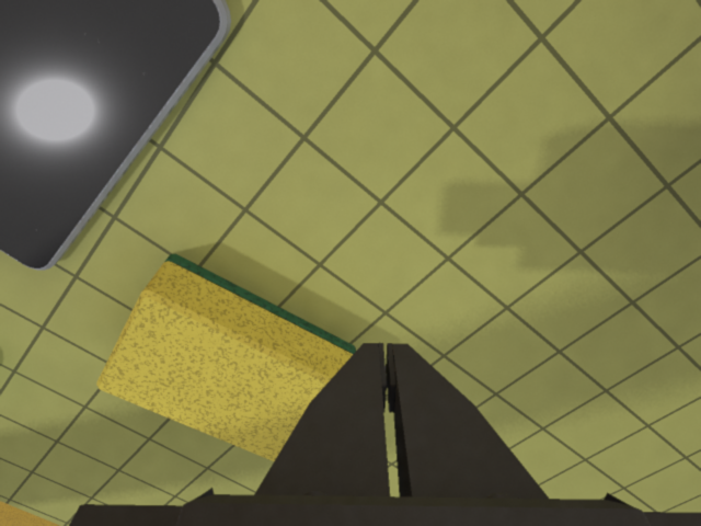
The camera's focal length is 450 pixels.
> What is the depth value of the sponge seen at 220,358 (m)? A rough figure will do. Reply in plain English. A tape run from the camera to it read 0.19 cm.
That 0.19 cm doesn't fit this picture. I'd estimate 0.19 metres.
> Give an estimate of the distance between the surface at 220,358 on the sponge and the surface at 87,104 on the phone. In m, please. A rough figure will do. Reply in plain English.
It comes to 0.11 metres.
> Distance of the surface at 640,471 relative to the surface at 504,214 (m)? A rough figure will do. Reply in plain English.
~0.2 metres
